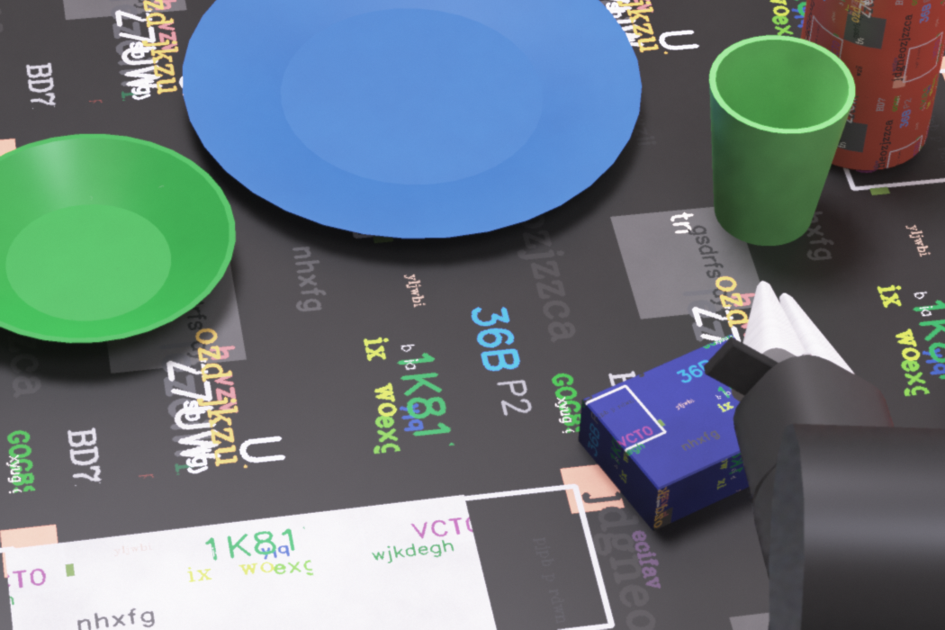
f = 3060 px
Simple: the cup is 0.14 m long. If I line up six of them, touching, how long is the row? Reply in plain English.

Going by the figure you gave, it's 0.84 m.

